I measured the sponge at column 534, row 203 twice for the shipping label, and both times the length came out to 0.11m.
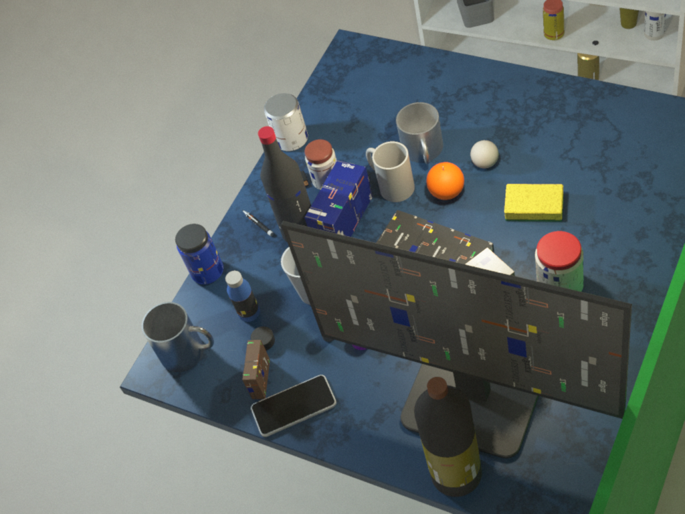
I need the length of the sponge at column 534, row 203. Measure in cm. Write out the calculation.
Physical span ≈ 11.0 cm (from the question)
There's nothing to calculate: the length is 11.0 cm.
